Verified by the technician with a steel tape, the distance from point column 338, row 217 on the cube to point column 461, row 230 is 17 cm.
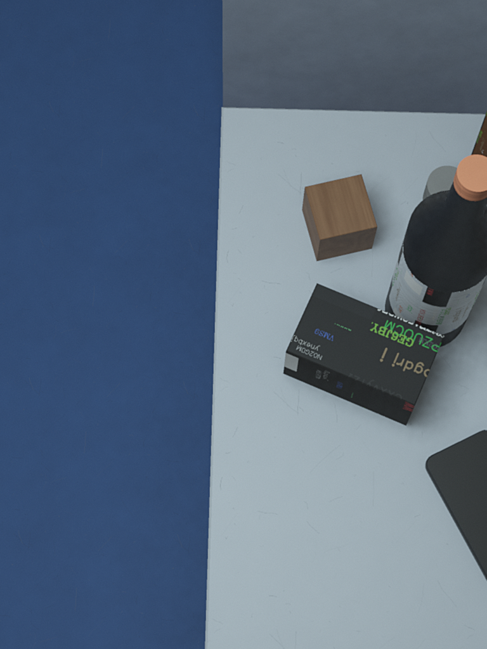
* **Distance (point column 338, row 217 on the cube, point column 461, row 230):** 17 cm
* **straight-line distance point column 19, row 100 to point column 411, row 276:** 96 cm
